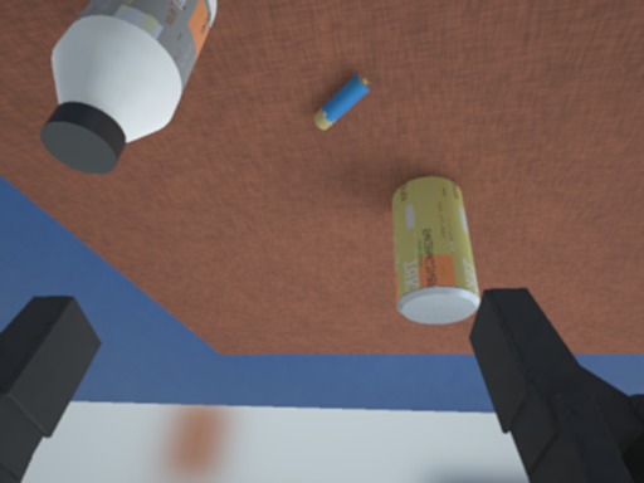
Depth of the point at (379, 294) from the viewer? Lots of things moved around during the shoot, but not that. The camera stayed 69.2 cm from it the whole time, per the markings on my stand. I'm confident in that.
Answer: 69.2 cm
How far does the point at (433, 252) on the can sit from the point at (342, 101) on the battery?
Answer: Roughly 16.4 cm
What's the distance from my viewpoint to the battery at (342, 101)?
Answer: Roughly 35.1 cm
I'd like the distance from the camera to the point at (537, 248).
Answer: Roughly 54.5 cm
